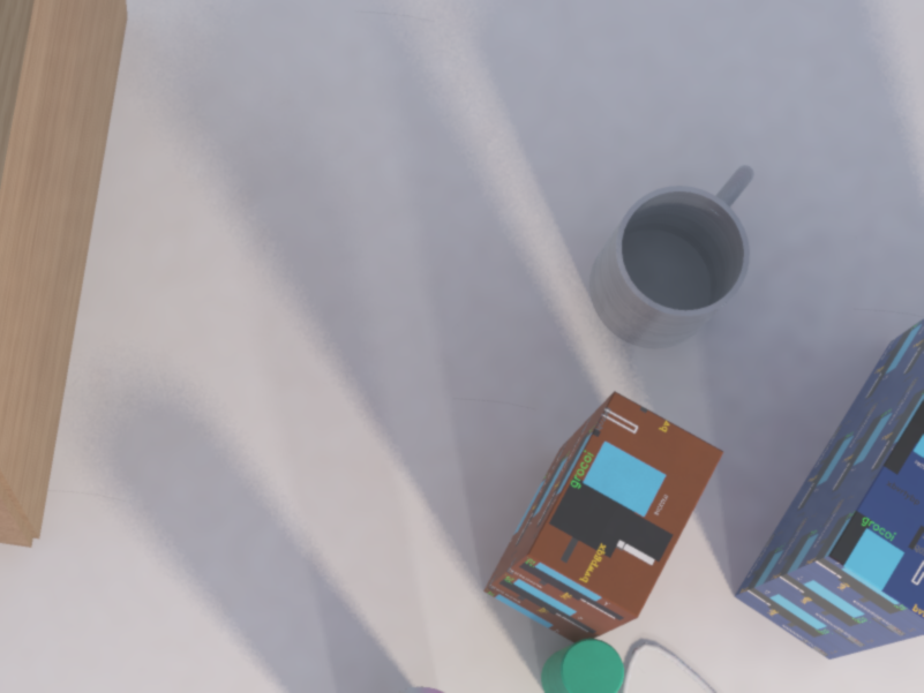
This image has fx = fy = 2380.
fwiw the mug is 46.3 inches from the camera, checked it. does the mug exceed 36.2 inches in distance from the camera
yes
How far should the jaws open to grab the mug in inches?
2.5
